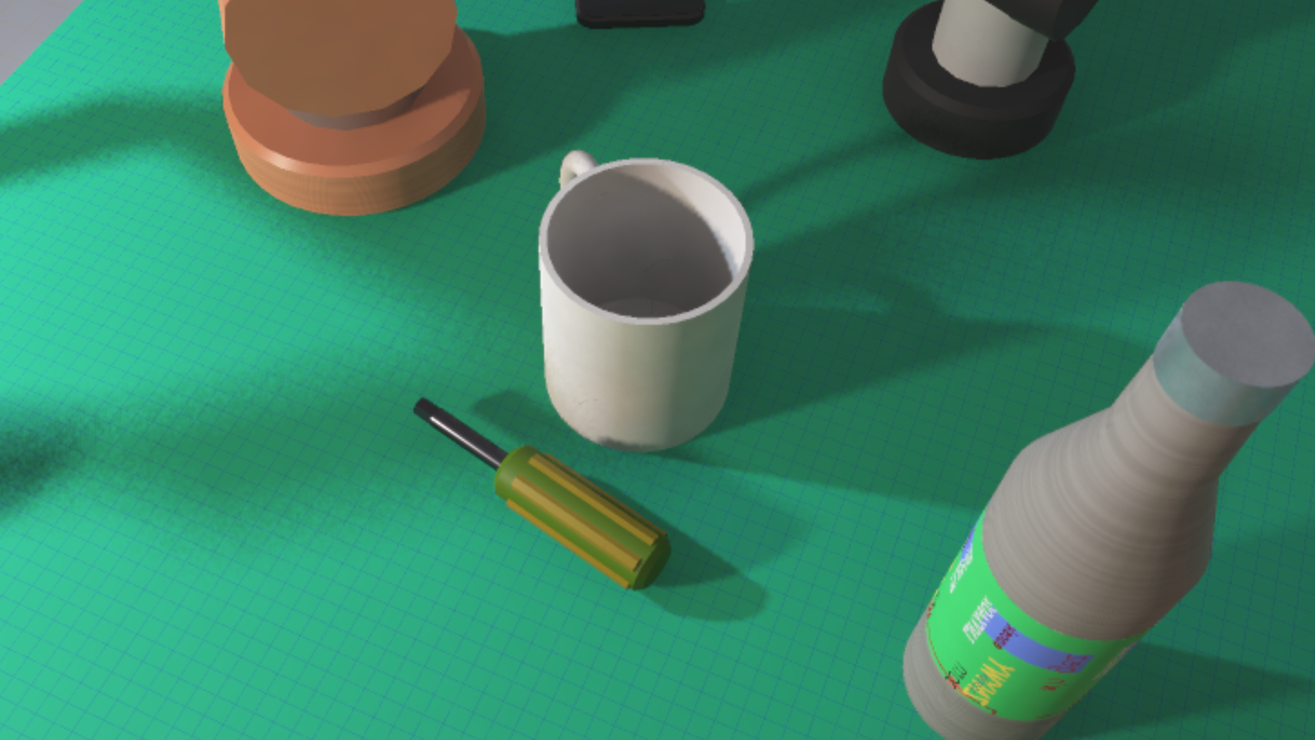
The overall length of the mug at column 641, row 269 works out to 122 mm.
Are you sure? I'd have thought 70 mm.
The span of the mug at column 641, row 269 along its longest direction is 122 mm.
